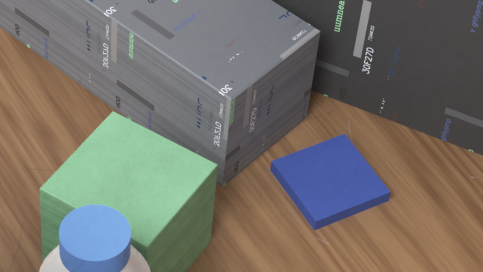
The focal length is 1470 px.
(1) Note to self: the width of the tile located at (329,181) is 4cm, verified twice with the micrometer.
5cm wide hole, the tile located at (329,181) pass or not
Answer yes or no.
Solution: yes
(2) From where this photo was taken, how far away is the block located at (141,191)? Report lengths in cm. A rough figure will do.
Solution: 58cm
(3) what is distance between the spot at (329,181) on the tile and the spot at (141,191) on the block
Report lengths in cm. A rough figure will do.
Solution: 11cm
